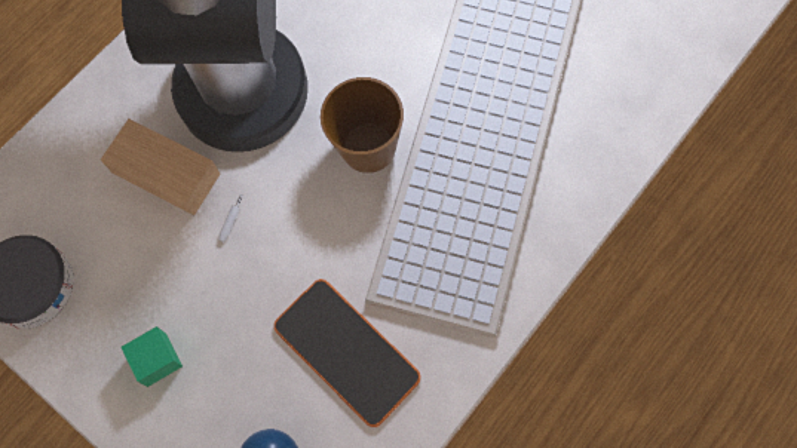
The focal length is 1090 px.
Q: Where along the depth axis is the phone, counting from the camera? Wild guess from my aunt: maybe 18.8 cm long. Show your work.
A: Physical size ≈ 14.0 cm
Edges: (295, 300), (399, 404)
Size in pixels = √((399 − 295)² + (404 − 300)²) = 147 px
Distance = focal length × physical size ÷ size in pixels = 1090 × 14.0 ÷ 147 = 103.8 cm
